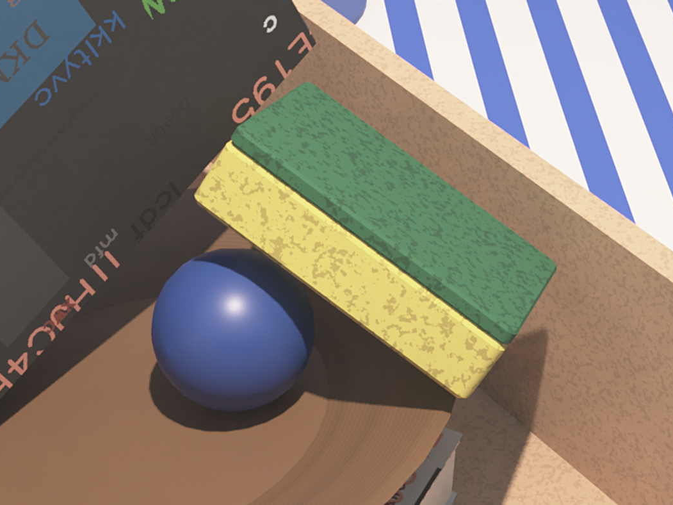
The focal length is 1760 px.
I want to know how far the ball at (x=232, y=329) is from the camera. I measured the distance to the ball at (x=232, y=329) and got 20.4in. 20.4in
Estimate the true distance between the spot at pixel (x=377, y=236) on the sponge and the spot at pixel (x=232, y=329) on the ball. 2.2in
